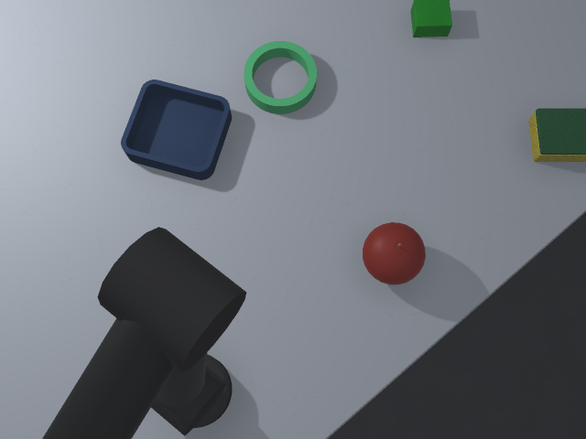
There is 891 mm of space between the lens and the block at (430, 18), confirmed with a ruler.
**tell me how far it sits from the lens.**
891 mm.

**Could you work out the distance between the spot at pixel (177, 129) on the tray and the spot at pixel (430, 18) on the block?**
378 mm.

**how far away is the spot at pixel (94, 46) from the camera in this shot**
912 mm.

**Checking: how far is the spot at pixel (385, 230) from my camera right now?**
771 mm.

